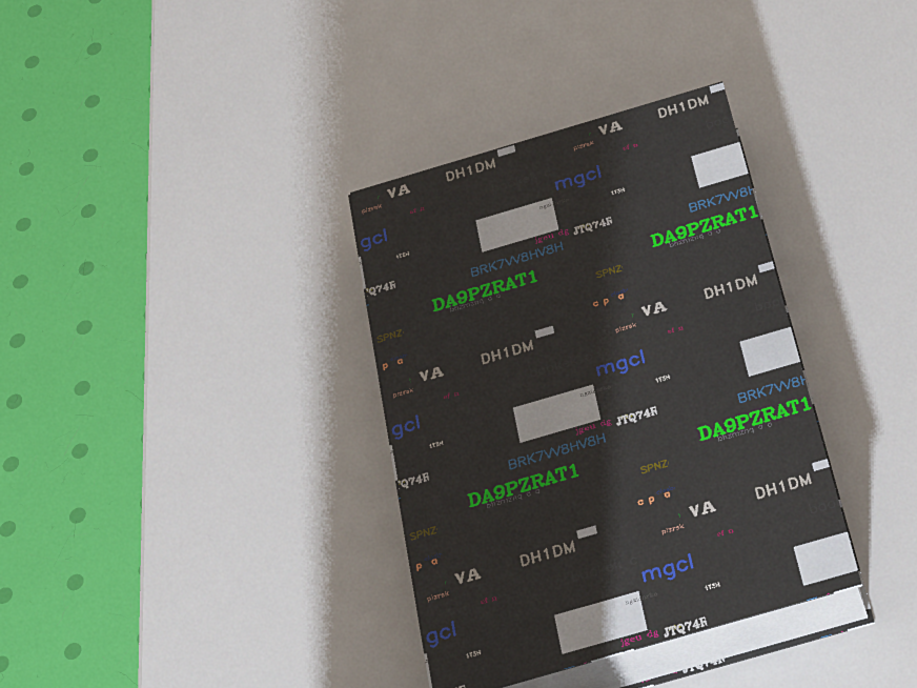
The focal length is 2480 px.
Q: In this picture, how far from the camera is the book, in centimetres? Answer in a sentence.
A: It's about 74.6cm away.
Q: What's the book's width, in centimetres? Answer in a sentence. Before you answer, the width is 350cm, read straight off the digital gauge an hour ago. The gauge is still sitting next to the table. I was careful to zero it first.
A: 350cm can't be right. It looks like about 12.8cm.
